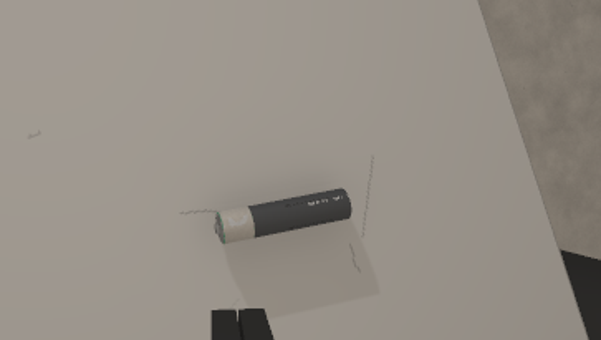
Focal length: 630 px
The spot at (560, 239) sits 140 cm from the camera.
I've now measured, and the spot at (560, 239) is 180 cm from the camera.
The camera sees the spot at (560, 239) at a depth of 180 cm.
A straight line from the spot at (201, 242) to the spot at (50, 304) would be 7 cm long.
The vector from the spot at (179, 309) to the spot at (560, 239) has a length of 170 cm.
